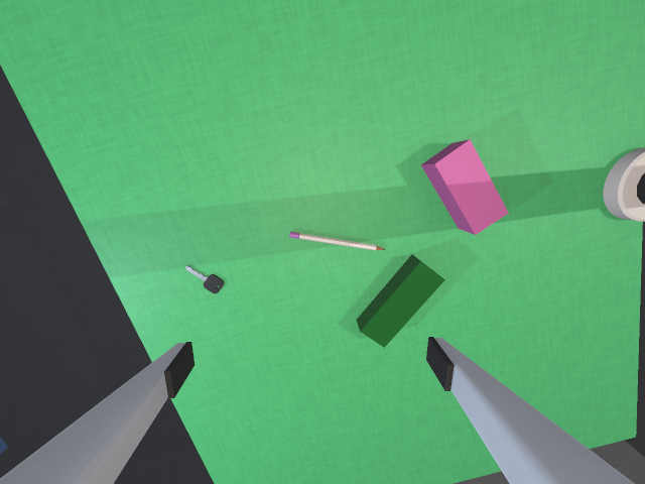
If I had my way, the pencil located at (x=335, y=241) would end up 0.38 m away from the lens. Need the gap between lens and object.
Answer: About 0.343 m from the camera.
